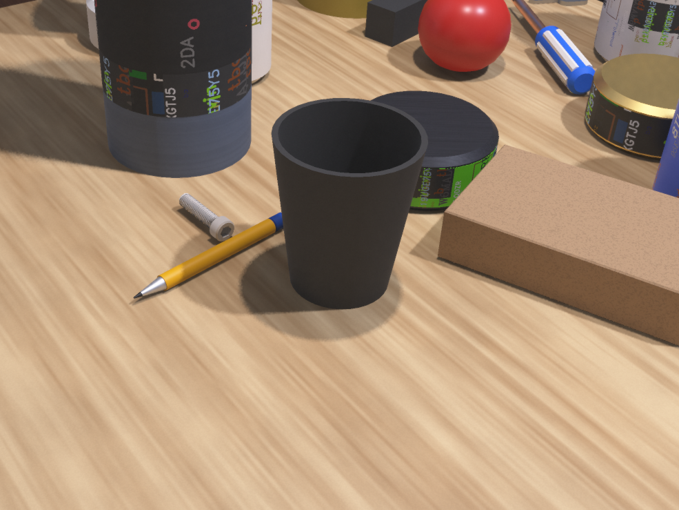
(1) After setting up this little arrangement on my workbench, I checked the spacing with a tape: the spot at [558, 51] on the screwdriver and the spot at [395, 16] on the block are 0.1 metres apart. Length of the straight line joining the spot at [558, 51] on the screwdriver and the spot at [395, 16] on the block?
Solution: Straight line: 0.1 metres.
